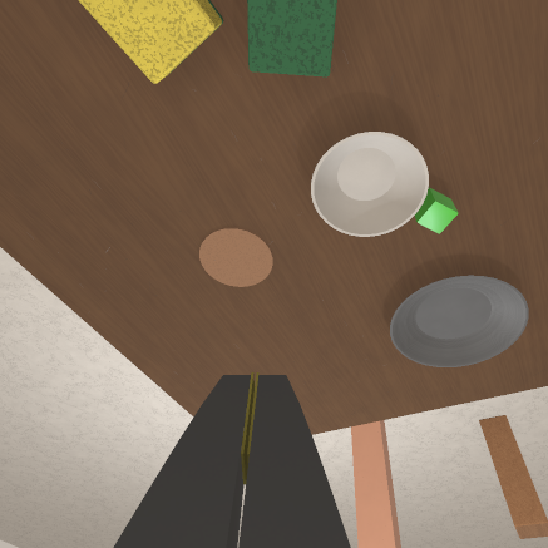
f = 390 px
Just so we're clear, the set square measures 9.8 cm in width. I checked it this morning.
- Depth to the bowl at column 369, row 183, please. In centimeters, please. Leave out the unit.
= 41
